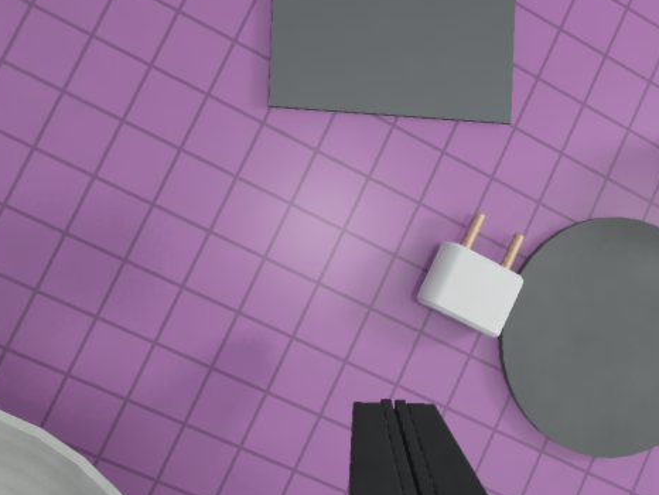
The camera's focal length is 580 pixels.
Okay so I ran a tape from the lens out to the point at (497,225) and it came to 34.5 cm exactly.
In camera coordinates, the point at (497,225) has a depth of 34.5 cm.
